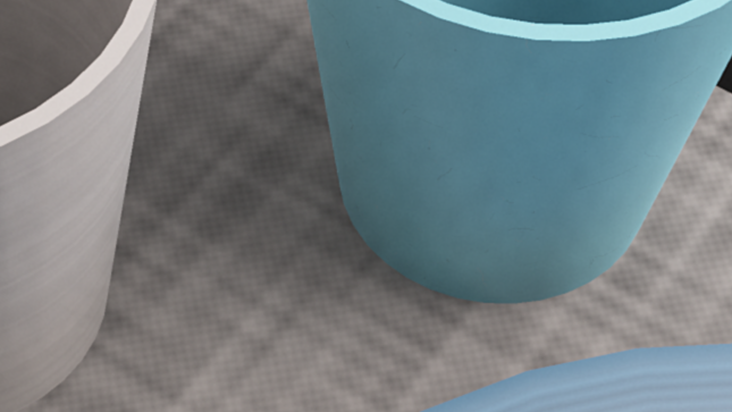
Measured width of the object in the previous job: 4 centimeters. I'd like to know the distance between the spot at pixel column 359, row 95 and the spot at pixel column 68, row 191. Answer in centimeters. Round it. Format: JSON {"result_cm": 5}
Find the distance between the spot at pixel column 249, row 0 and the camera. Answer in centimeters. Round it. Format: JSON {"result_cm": 42}
